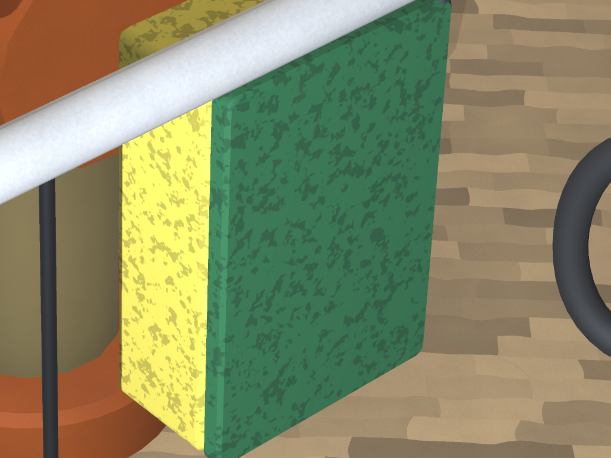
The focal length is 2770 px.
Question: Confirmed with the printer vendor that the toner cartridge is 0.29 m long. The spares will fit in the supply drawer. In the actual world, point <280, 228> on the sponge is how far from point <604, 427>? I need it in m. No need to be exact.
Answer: 0.52 m

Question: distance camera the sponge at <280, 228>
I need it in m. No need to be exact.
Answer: 0.59 m

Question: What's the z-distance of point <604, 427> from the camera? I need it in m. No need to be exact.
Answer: 1.1 m

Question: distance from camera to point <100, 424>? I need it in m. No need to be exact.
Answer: 1.04 m

